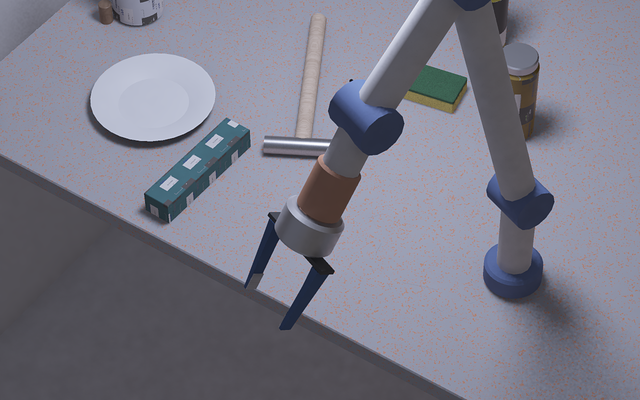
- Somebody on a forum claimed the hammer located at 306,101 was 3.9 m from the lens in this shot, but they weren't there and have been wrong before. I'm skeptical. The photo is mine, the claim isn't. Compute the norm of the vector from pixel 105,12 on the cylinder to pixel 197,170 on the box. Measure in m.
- About 0.4 m.
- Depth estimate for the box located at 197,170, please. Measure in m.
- About 2.8 m.
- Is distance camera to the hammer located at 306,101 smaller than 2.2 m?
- No.
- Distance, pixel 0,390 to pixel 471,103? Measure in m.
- About 1.2 m.
